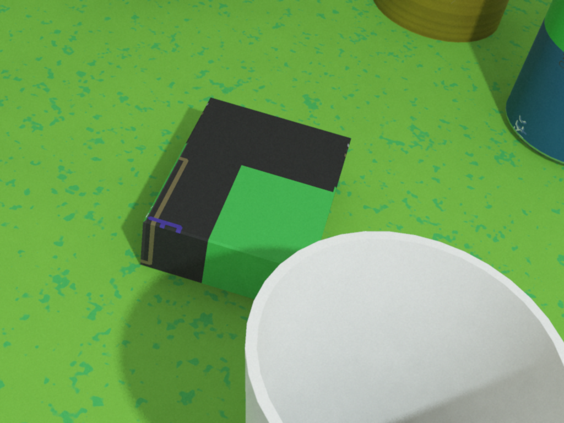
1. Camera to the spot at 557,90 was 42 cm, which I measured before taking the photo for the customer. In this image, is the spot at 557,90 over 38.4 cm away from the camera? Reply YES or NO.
YES
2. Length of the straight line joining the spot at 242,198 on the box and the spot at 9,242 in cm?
10.1 cm
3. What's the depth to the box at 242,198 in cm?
34.6 cm
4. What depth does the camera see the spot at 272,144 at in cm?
37.4 cm
